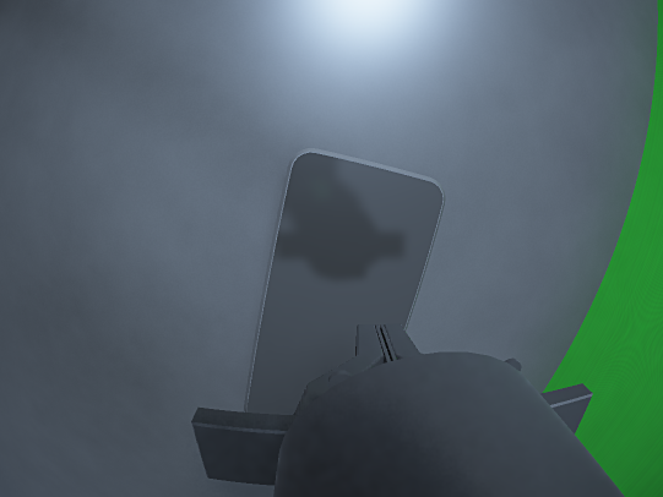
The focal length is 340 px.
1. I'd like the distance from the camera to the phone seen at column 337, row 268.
Roughly 15.4 centimeters from the viewpoint.
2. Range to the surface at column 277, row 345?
About 16.3 centimeters from the camera.
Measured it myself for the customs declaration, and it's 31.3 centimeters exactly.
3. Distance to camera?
It's 31.3 centimeters away.
